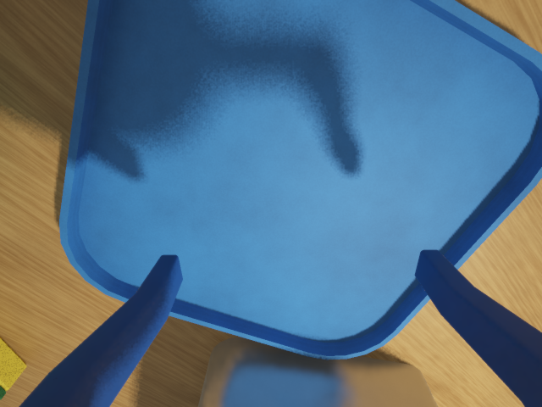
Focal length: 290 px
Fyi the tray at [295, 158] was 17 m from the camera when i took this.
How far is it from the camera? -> 17 m can't be right. It looks like about 0.156 m.
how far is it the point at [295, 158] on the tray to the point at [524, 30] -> 0.117 m.
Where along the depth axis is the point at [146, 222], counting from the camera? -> 0.174 m.
